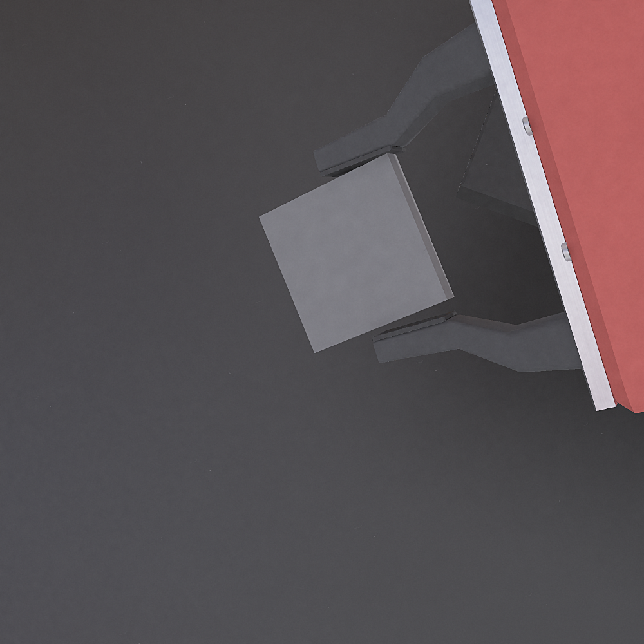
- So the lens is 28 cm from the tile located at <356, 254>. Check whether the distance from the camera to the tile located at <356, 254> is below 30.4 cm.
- yes
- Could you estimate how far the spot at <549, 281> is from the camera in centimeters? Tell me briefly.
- 137.4 cm.
